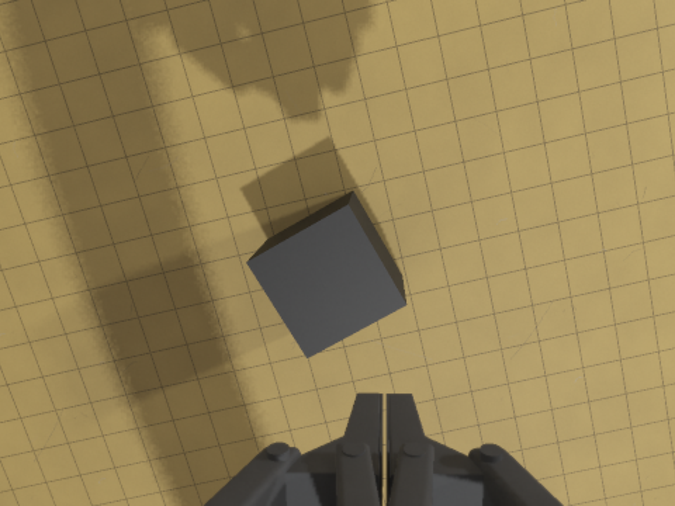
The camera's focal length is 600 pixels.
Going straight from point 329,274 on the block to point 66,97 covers 15 centimeters.
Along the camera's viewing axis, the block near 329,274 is 25 centimeters out.
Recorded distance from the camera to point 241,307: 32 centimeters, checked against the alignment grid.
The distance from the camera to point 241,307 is 32 centimeters.
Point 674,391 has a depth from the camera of 31 centimeters.
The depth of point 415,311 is 31 centimeters.
